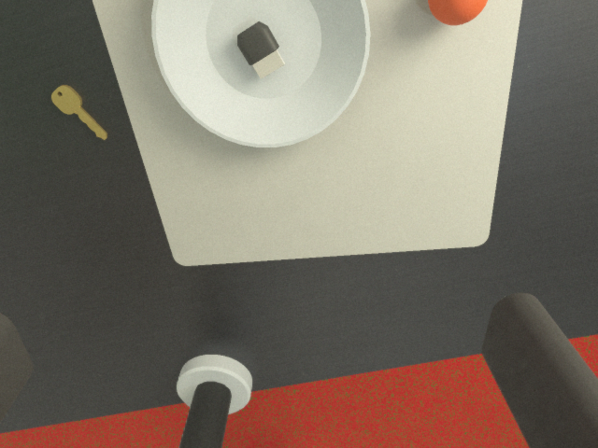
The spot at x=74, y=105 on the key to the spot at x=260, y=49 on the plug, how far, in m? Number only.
0.167
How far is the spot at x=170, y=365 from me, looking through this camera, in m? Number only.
0.529
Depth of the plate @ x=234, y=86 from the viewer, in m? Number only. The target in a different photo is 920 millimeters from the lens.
0.347
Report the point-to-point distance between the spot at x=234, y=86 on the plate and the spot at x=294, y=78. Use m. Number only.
0.048
